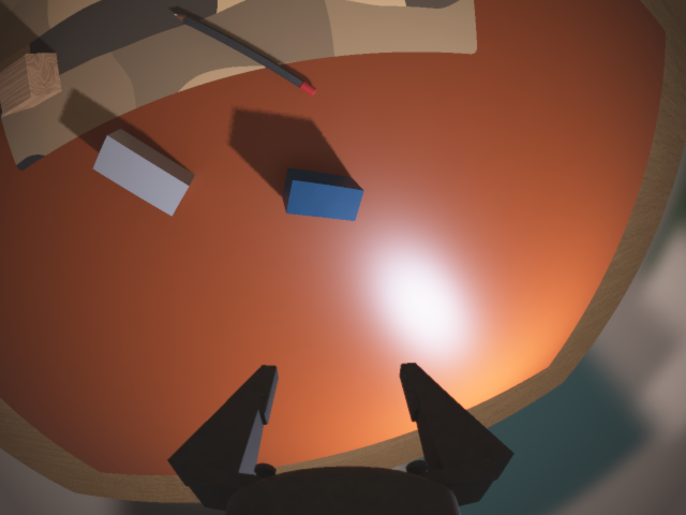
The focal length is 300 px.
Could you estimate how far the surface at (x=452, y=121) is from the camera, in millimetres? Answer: 293 millimetres
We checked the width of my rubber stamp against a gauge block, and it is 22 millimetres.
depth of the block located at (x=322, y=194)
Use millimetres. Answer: 262 millimetres
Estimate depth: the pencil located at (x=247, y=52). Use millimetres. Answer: 200 millimetres
